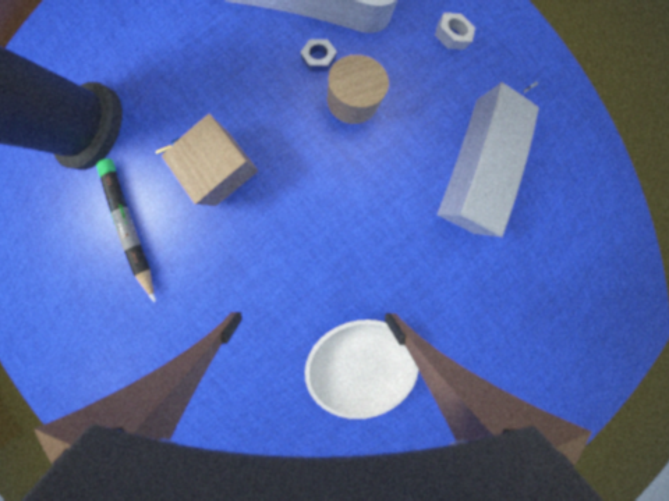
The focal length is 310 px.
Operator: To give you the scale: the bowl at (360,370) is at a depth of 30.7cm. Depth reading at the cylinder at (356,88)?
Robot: 23.4cm
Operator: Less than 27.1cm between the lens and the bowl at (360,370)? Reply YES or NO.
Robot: NO
